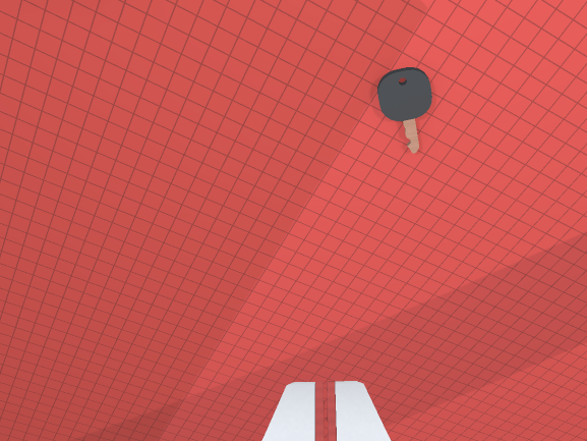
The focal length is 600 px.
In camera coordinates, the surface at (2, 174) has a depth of 34.2 cm.
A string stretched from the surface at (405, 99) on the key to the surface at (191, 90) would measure 10.8 cm.
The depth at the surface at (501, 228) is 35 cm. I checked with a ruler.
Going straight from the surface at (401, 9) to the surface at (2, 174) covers 23.2 cm.
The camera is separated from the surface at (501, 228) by 35 cm.
